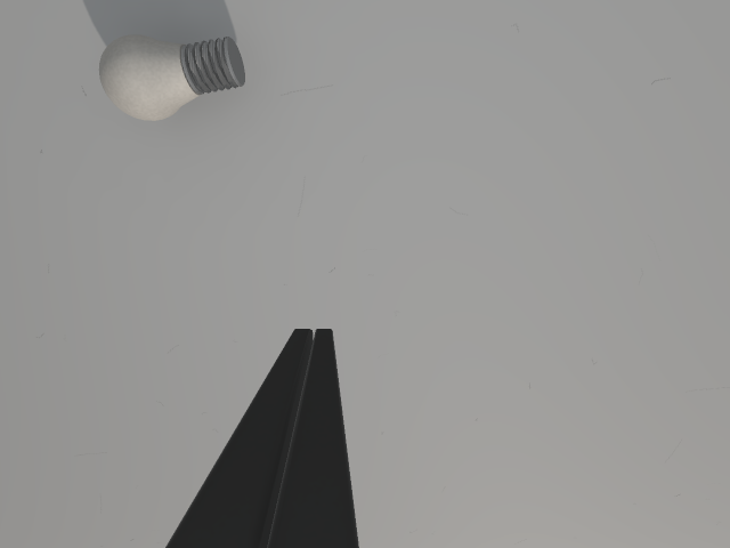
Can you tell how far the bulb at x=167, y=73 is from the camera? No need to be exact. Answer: 10 centimeters
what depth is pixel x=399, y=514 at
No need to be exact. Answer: 19 centimeters
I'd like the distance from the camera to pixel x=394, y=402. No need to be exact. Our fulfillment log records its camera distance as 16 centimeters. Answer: 16 centimeters
